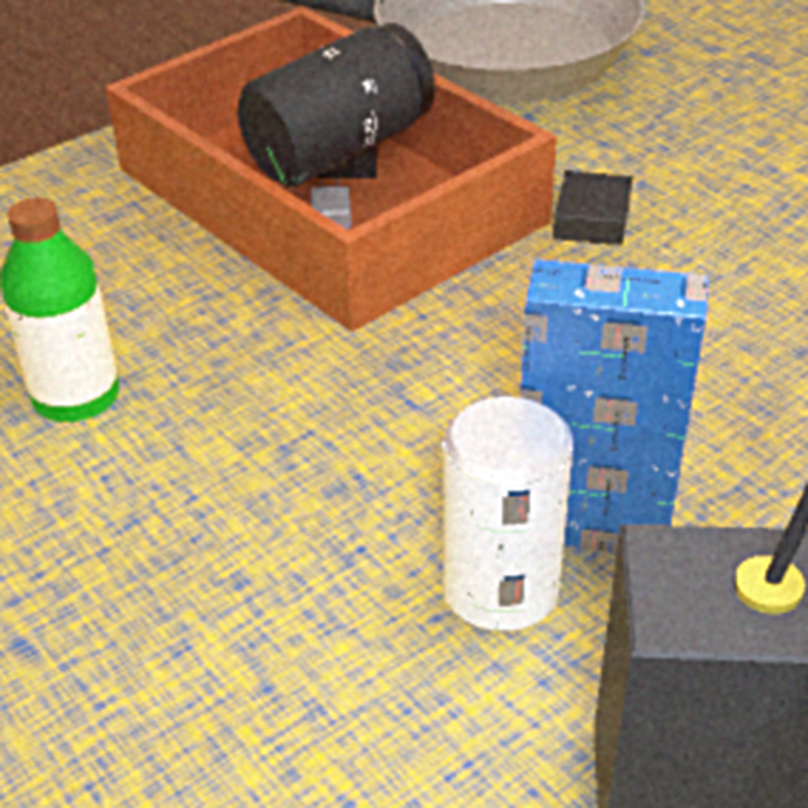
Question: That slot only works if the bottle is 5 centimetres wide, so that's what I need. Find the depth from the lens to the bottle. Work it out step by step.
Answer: True size ≈ 5.8 cm
Edges: (9, 321), (99, 298)
Apparent size = √((99 - 9)² + (321 - 298)²) = 93 px
Focal length ≈ 1380 px
Distance = focal length × true size / apparent size = 1380 × 5.8 / 93 = 86.1 cm
